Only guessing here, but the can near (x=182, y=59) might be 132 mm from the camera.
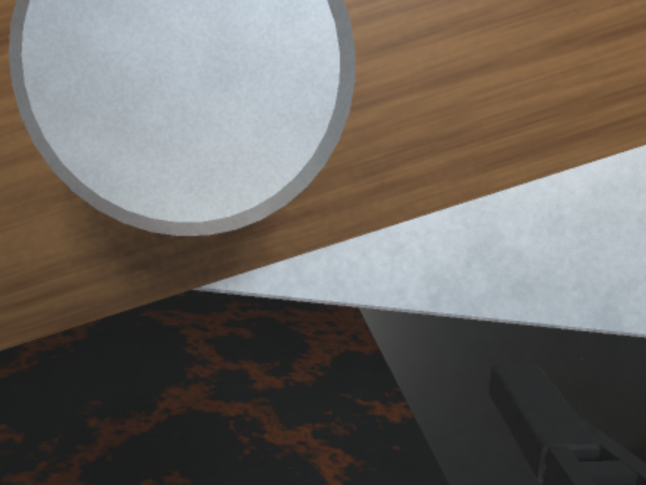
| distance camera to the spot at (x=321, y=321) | 1134 mm |
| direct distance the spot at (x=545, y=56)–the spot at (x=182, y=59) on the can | 169 mm |
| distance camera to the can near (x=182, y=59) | 130 mm |
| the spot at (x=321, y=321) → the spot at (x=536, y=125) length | 904 mm |
